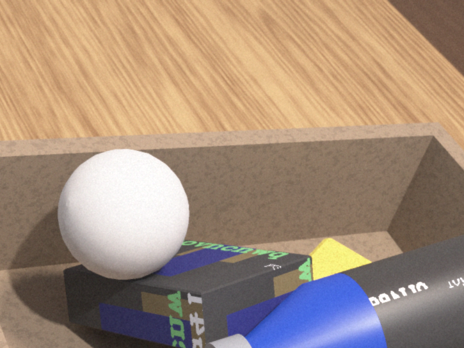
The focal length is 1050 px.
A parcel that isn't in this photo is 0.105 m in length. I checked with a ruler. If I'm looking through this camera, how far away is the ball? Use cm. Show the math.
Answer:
Physical size ≈ 5.5 cm
Edges: (59, 198), (186, 230)
Apparent size = √((186 − 59)² + (230 − 198)²) = 131 px
Depth = focal length × physical size ÷ apparent size = 1050 × 5.5 ÷ 131 = 44.1 cm
